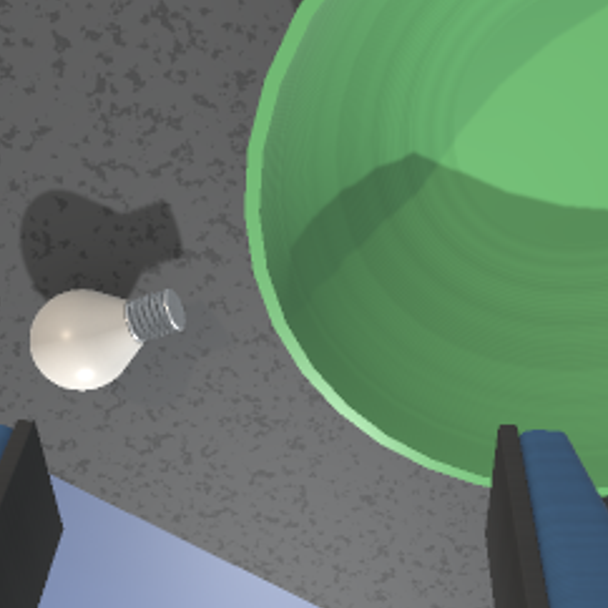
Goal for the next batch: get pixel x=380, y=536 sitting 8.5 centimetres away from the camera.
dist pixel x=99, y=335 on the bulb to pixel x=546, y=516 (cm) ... 17.7
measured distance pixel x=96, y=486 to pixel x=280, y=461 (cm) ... 6
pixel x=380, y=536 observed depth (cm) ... 32.7
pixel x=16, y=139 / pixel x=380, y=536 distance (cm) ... 17.6
